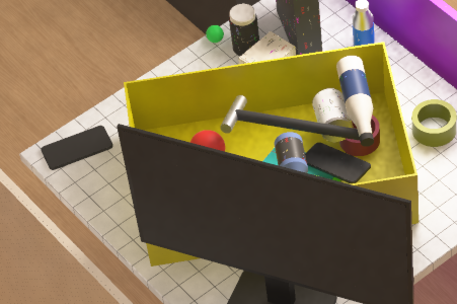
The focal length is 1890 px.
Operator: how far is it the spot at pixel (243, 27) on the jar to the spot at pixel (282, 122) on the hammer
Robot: approximately 1.1 ft
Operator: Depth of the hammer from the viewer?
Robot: approximately 13.9 ft
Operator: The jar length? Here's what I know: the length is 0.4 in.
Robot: I think there's been a mix-up: it looks like 0.4 ft, not 0.4 in.
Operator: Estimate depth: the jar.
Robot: approximately 14.6 ft
